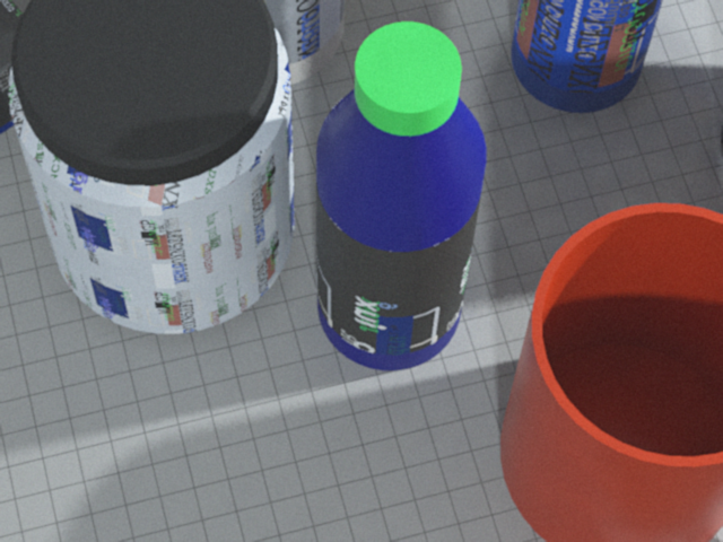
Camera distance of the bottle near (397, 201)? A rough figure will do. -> 0.55m
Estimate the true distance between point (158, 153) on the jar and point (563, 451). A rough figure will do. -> 0.15m
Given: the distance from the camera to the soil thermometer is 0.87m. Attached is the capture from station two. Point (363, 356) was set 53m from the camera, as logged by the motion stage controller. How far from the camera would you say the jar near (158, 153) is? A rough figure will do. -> 0.55m
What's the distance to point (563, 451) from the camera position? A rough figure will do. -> 0.56m
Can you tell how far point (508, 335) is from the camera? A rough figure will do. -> 0.67m
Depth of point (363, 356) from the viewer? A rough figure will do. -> 53m can't be right. It looks like about 0.65m.
